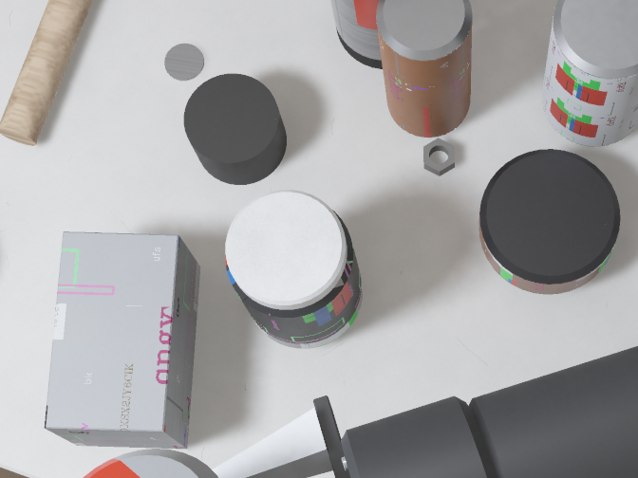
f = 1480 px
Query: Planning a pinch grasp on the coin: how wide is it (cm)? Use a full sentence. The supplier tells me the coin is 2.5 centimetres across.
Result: For the coin, the width is 2.5 centimetres.
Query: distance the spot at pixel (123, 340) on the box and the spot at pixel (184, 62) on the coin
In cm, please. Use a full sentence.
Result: Measured point to point, the spot at pixel (123, 340) on the box and the spot at pixel (184, 62) on the coin are 21.2 centimetres apart.
